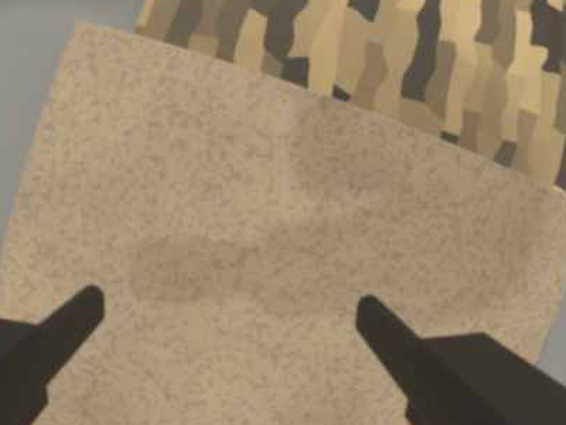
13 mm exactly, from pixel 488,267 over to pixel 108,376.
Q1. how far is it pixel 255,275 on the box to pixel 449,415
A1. 106 mm.

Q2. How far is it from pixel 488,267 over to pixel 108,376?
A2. That 13 mm doesn't fit this picture. I'd estimate 173 mm.

